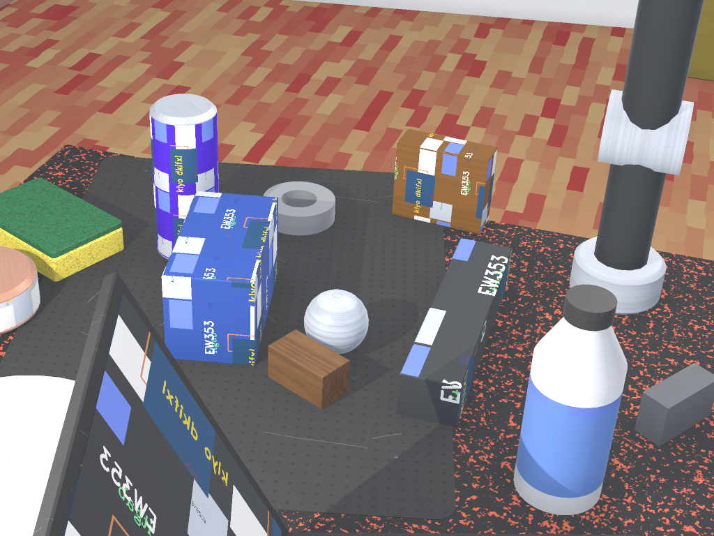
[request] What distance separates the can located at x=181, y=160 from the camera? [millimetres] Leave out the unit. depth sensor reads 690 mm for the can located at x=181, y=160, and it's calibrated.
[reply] 690
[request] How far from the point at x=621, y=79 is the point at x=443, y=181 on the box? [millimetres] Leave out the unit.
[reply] 1889
